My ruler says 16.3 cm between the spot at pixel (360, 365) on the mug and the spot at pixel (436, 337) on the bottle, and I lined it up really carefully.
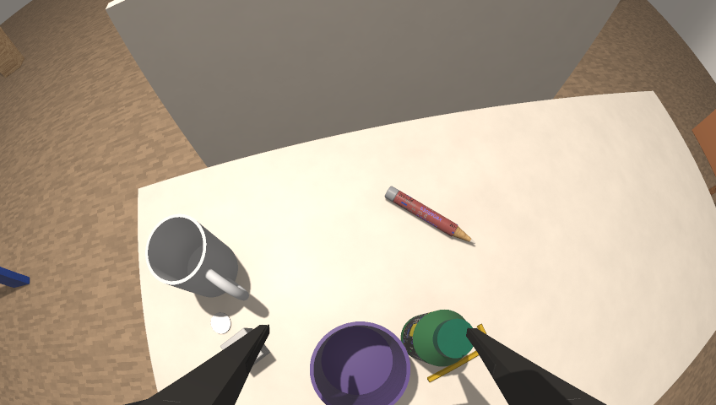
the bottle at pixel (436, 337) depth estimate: 29.6 cm
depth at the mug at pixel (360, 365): 40.8 cm
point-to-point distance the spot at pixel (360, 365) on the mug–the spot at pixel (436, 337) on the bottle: 16.3 cm
